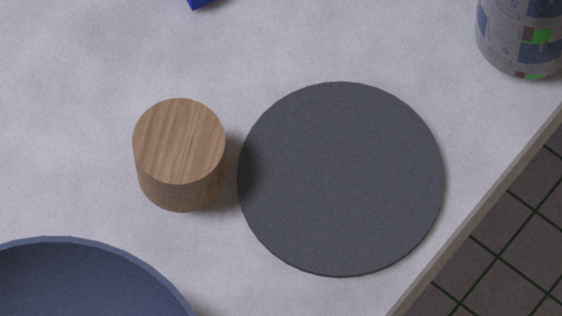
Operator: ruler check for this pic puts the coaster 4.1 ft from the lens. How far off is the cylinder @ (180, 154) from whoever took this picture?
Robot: 4 ft
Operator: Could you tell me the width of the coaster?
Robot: 0.3 ft
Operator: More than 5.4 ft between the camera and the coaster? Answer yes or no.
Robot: No
